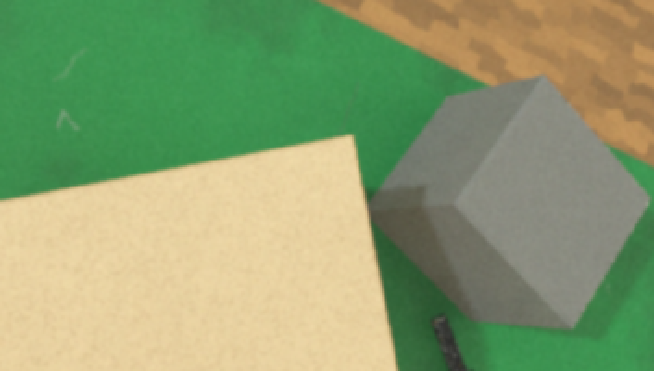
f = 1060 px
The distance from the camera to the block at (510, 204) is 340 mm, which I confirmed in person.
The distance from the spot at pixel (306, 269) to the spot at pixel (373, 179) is 117 mm.
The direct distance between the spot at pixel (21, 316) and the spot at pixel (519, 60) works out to 1622 mm.
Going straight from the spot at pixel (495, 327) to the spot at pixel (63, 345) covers 207 mm.
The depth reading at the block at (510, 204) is 340 mm.
